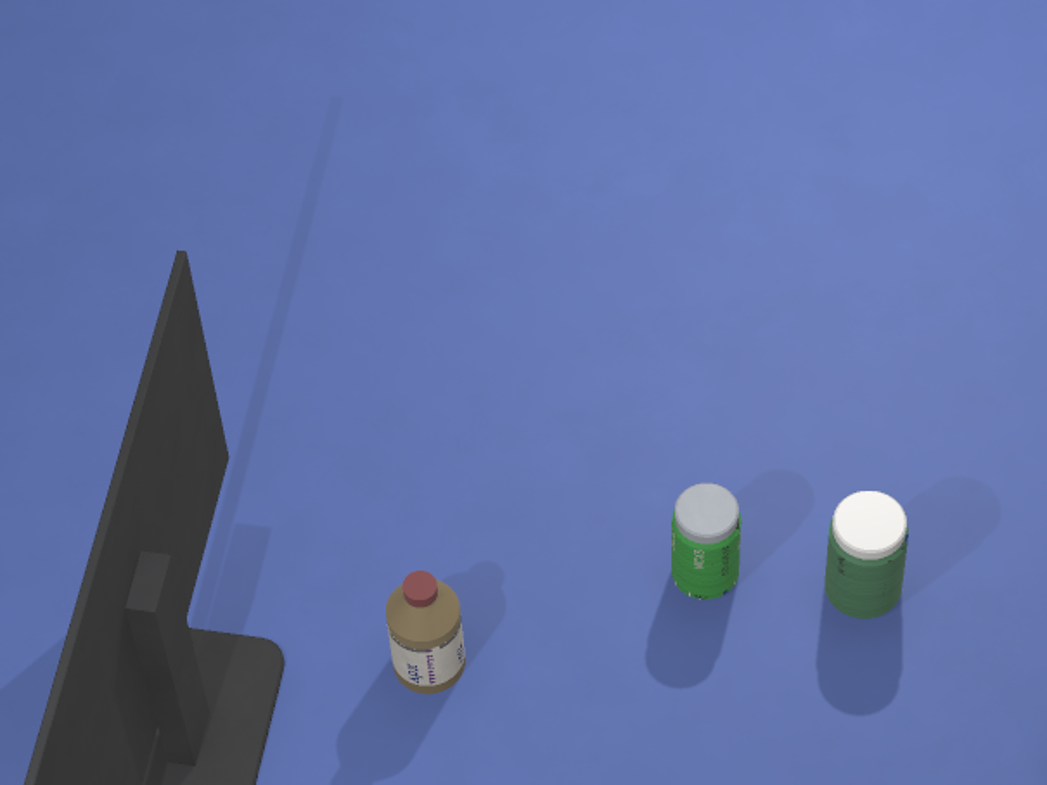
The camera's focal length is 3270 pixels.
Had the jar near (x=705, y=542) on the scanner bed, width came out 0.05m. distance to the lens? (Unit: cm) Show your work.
Real span ≈ 5.0 cm (given)
Endpoints: (672, 541), (739, 541)
Span in pixels = 739 - 672 = 67 px
Distance from the camera = focal length * real span / span in pixels = 3270 * 5.0 / 67 = 244.0 cm
